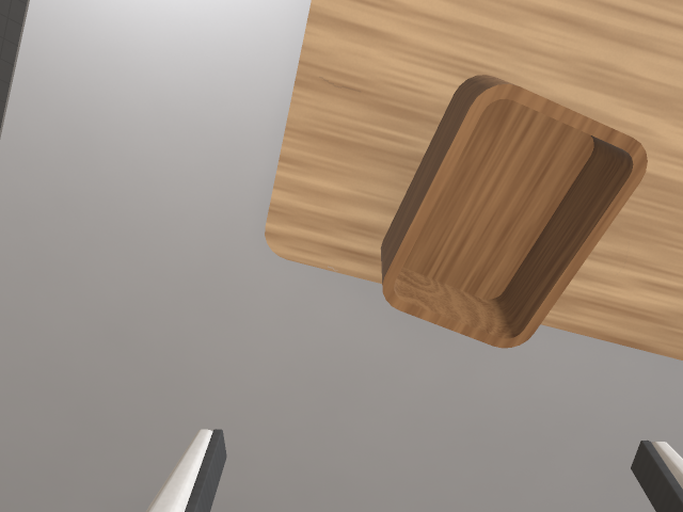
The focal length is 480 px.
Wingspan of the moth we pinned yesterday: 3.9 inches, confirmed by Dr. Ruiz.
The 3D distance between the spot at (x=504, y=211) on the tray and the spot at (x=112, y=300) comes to 7.6 inches.
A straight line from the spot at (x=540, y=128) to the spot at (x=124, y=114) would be 6.7 inches long.
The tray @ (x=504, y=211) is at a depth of 8.1 inches.
